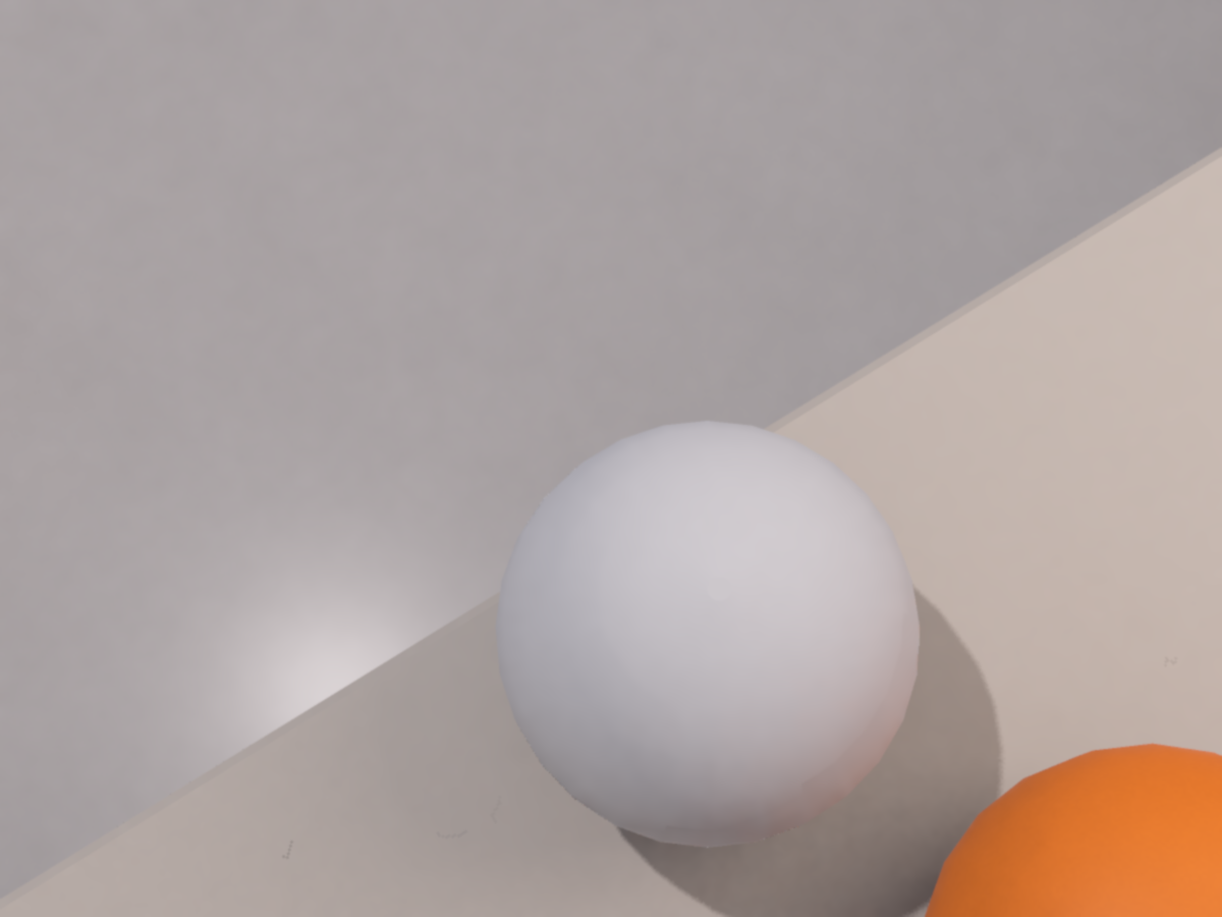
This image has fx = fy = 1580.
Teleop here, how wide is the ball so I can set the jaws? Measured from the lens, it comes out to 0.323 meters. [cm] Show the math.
Distance from the camera ≈ 32.3 cm (given)
Opposite edges: (528, 742), (888, 525)
Apparent size = √((888 - 528)² + (742 - 525)²) = 420 px
Actual size = distance from the camera × apparent size / focal length = 32.3 × 420 / 1580 = 8.6 cm
